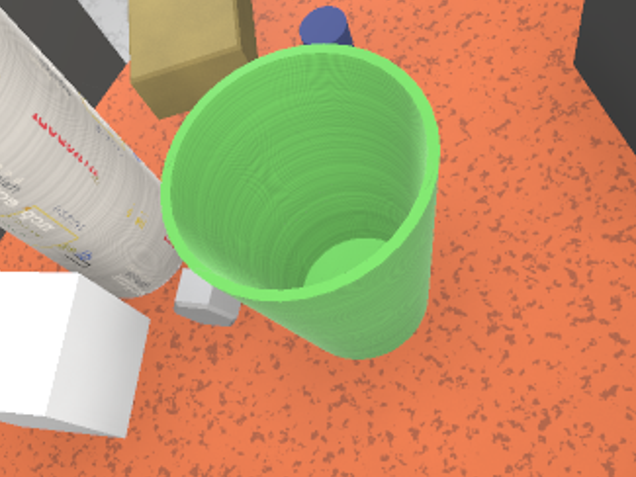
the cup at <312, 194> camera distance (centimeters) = 23.2
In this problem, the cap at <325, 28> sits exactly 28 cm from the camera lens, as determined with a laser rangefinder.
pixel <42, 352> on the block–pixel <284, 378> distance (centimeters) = 9
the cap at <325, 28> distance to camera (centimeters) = 28
